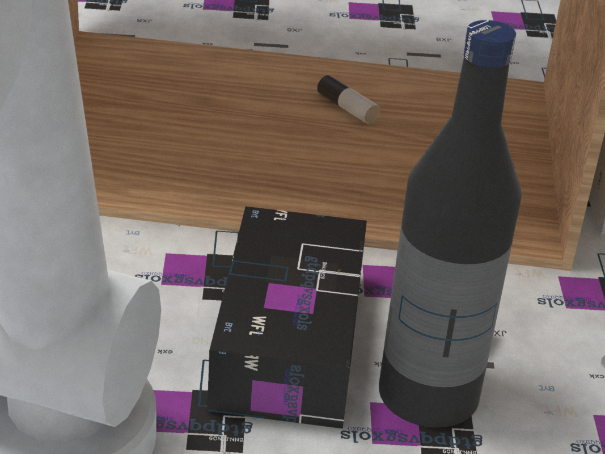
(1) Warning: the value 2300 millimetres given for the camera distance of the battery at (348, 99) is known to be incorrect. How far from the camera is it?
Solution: ~1254 millimetres.
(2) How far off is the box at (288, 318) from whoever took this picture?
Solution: ~925 millimetres.
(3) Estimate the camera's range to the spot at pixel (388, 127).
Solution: ~1249 millimetres.
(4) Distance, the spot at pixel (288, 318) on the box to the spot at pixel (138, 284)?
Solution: ~148 millimetres.
